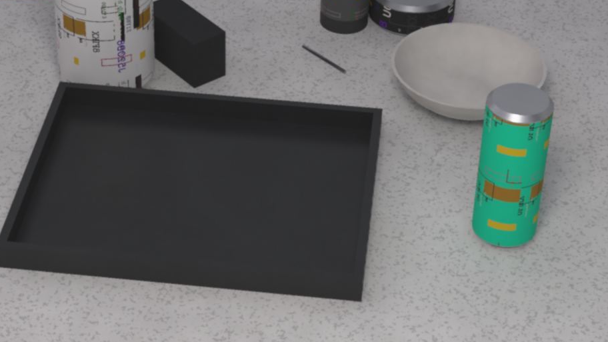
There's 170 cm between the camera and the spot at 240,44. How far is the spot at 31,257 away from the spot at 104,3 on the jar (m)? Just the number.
0.27
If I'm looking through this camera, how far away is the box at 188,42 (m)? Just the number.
1.61
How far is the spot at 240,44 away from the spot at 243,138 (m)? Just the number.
0.17
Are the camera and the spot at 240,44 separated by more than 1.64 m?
Yes.
